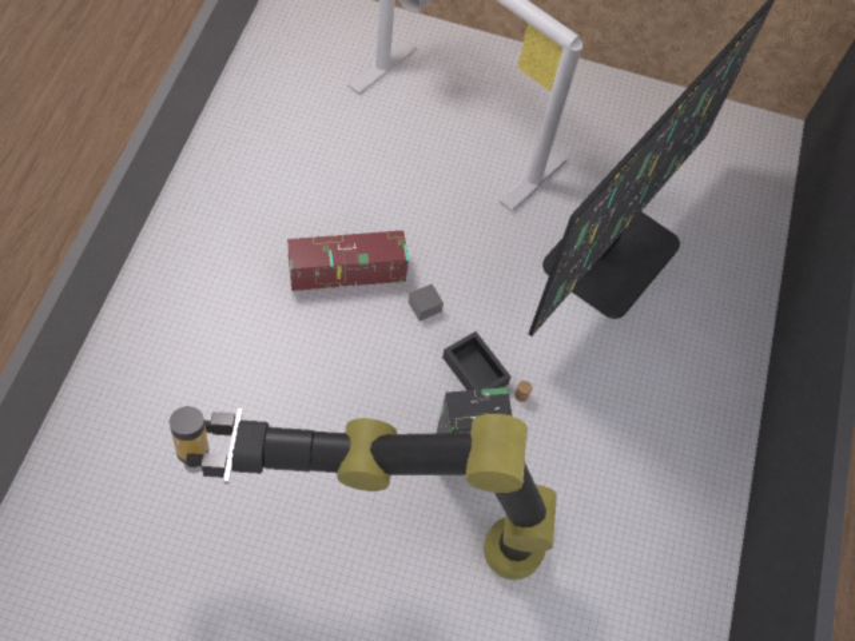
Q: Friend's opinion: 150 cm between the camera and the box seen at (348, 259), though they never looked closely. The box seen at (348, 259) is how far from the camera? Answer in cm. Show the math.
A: Actual span ~ 8.3 cm
Endpoints: (346, 235), (350, 284)
Apparent span = sqrt((350 - 346)**2 + (284 - 235)**2) = 49 px
Focal length ~ 1080 px
Distance = focal length * actual span / apparent span = 1080 * 8.3 / 49 = 182.9 cm
